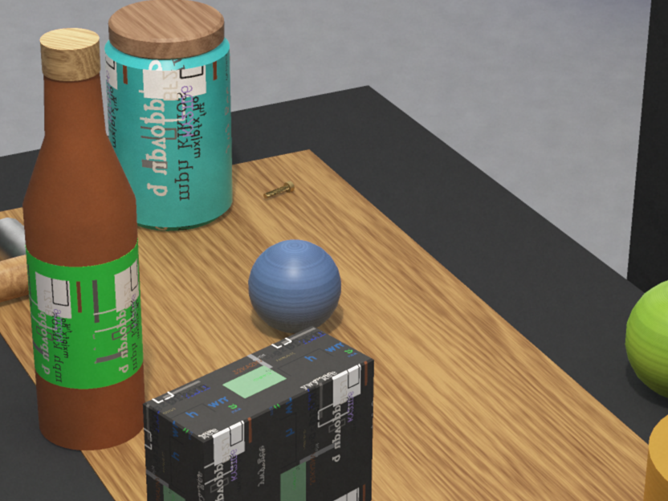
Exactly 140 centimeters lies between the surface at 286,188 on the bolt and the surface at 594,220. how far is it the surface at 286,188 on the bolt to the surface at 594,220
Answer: 140 centimeters
